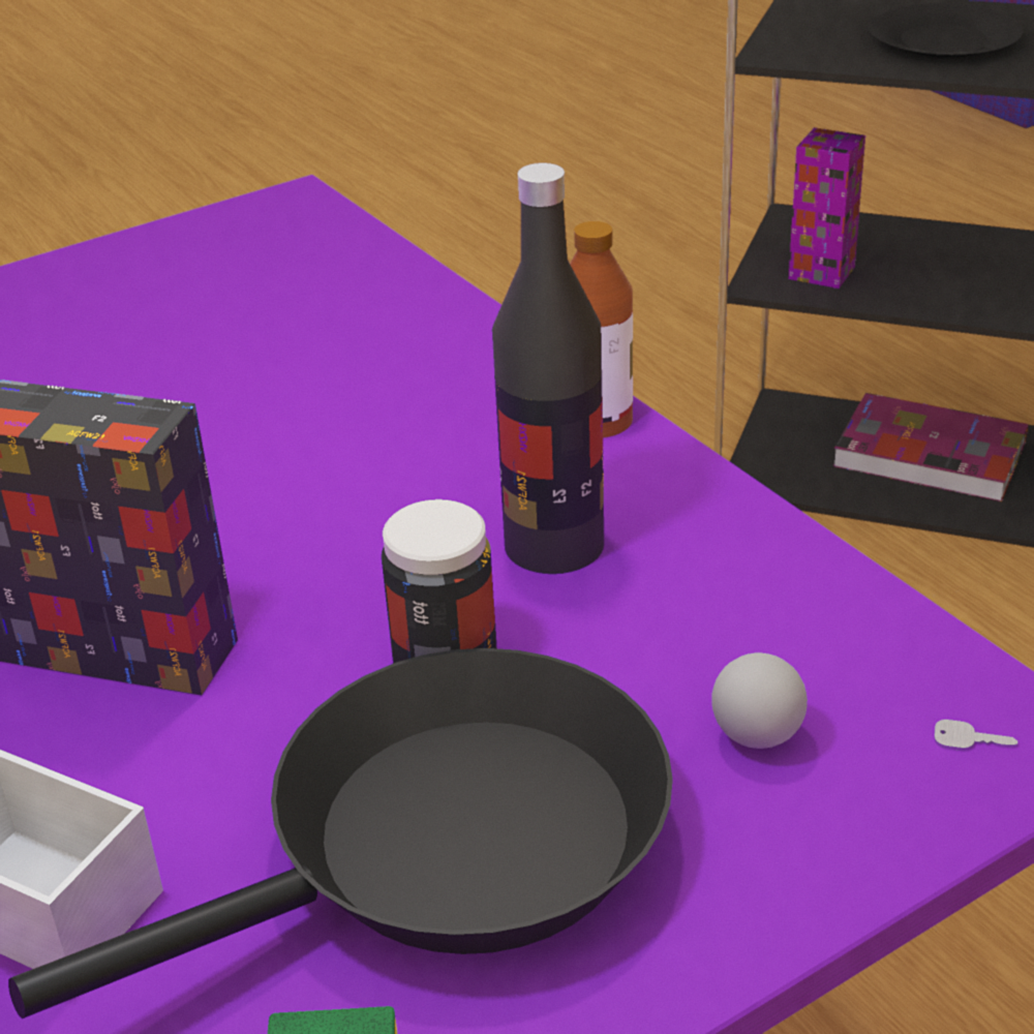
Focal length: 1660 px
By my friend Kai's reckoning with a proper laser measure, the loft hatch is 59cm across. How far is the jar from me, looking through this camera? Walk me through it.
True size ≈ 7.1 cm
Edges: (384, 585), (492, 573)
Apparent size = √((492 - 384)² + (585 - 573)²) = 109 px
Depth = focal length × true size / apparent size = 1660 × 7.1 / 109 = 108.1 cm
